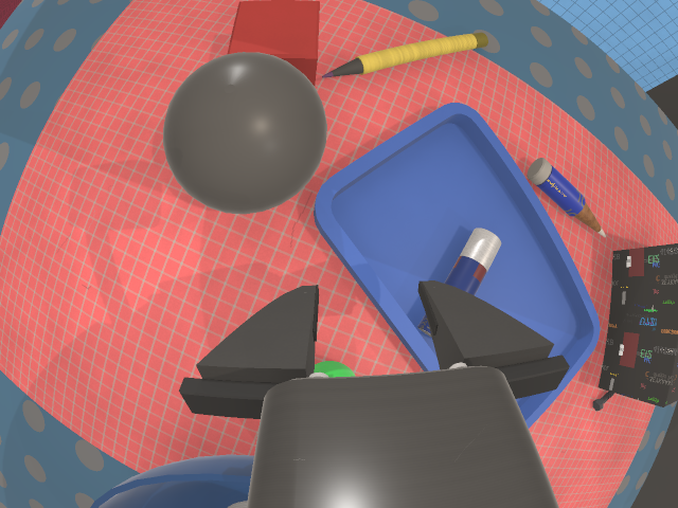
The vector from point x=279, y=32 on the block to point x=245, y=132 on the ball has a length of 7.6 centimeters.
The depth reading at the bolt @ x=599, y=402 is 18.2 centimeters.
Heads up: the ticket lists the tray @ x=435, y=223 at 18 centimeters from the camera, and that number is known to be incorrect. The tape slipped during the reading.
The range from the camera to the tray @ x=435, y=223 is 17.8 centimeters.
